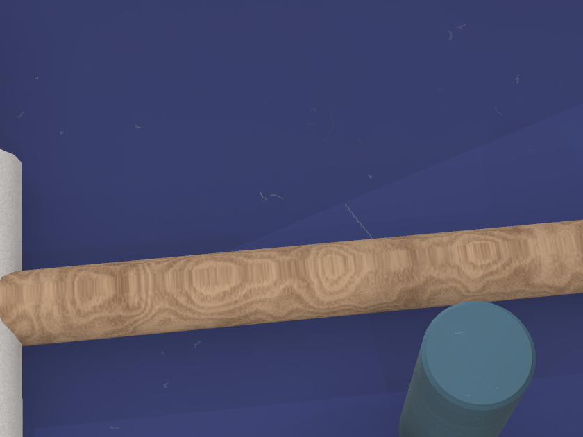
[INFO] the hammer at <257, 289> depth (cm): 39
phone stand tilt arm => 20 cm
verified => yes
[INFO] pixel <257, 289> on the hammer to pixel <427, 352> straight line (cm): 8
